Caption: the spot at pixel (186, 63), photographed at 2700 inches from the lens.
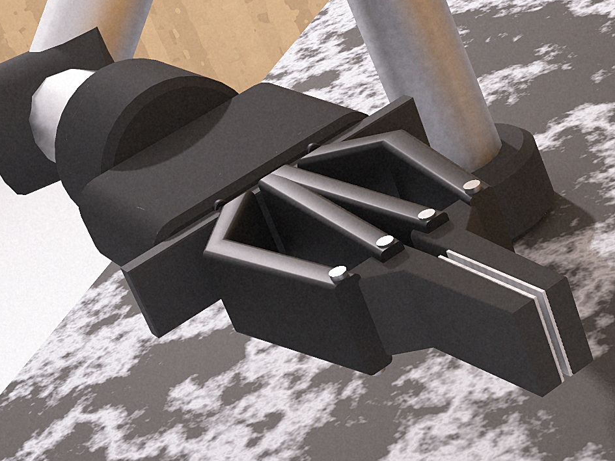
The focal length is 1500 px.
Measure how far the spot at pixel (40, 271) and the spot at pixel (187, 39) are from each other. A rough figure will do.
Approx. 26 inches.
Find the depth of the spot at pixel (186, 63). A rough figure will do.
I think there's been a mix-up: it looks like 131 inches, not 2700 inches.
